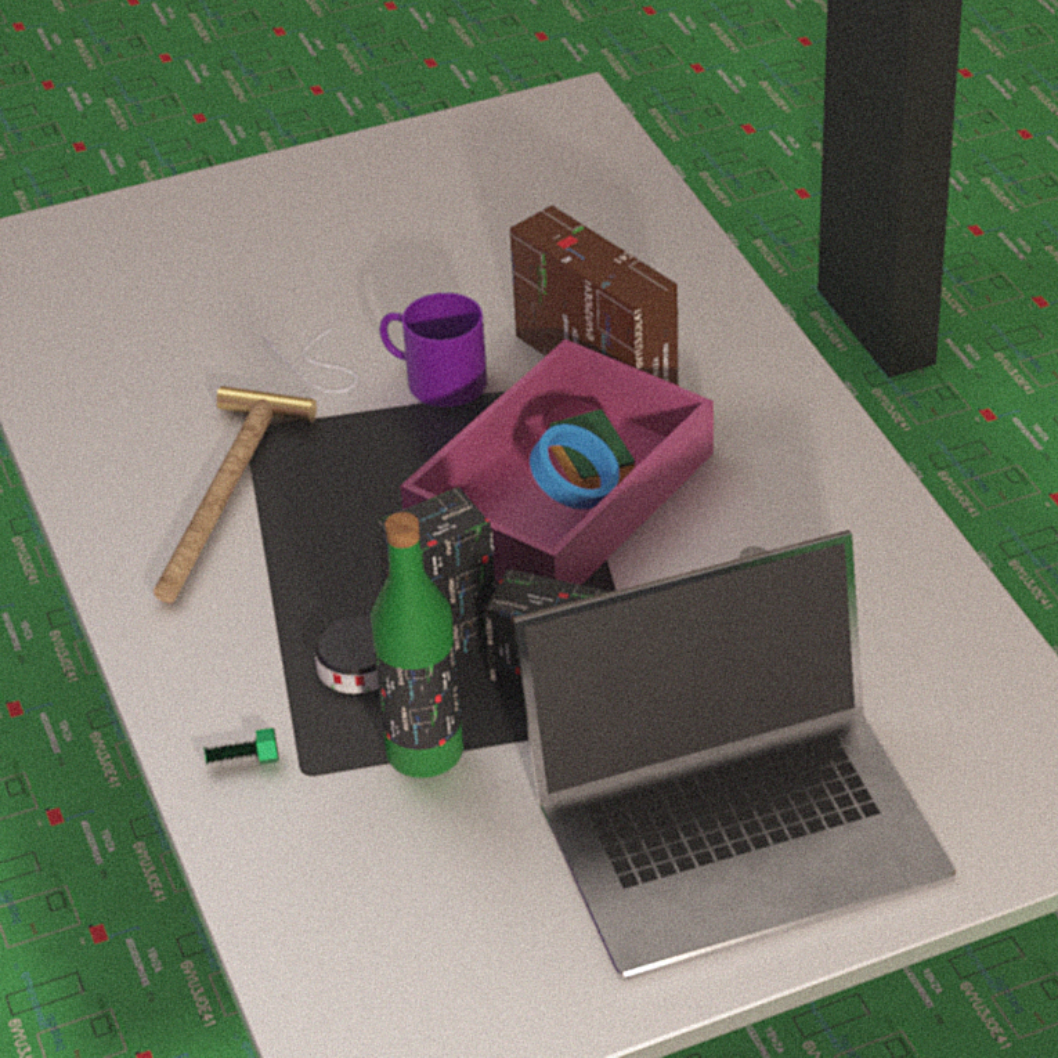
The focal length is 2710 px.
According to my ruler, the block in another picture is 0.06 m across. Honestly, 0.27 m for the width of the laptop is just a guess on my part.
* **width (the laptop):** 0.34 m
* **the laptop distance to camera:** 2.66 m
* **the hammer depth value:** 2.95 m
